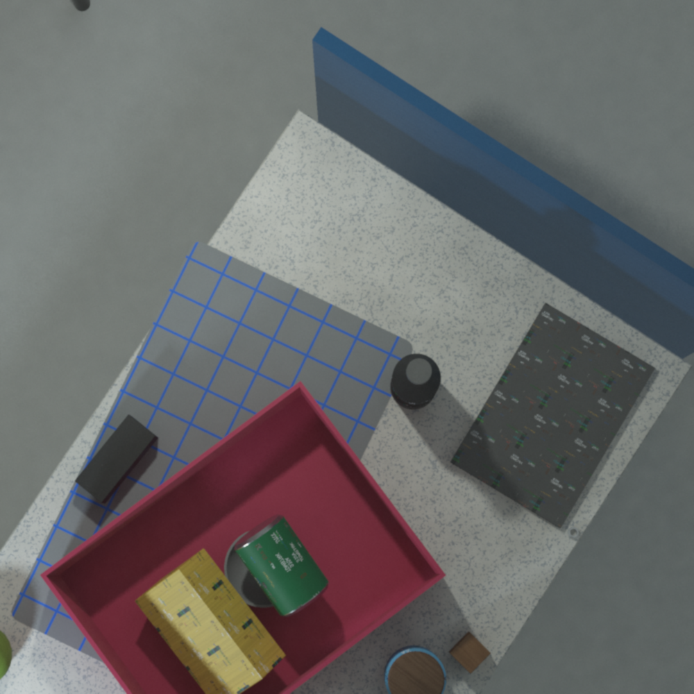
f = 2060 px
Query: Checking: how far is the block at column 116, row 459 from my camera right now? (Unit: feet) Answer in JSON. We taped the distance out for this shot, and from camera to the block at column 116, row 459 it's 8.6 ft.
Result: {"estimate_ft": 8.6}
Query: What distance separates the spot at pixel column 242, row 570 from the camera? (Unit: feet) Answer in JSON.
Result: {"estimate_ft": 8.7}
